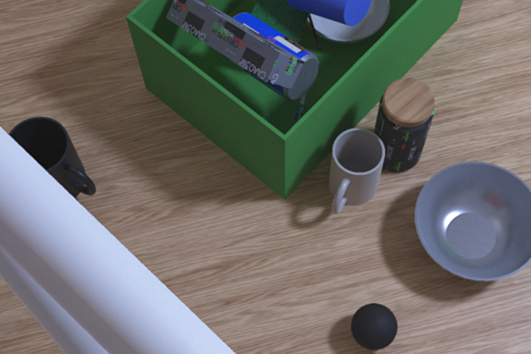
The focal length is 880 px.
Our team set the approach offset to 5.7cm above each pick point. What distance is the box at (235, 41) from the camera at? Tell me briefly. Around 103.9cm.
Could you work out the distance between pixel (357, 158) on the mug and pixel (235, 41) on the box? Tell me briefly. Somewhere around 24.2cm.
